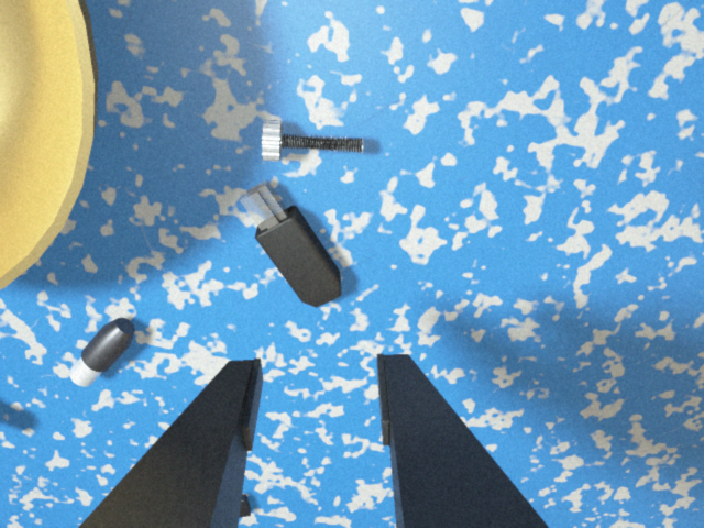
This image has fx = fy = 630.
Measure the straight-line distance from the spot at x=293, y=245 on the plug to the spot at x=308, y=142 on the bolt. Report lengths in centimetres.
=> around 4.1 centimeters
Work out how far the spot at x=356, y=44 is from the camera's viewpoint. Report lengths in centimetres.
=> around 21.7 centimeters
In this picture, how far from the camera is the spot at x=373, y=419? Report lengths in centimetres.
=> around 30.3 centimeters
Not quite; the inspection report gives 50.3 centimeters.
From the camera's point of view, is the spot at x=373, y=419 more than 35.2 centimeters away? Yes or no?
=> yes
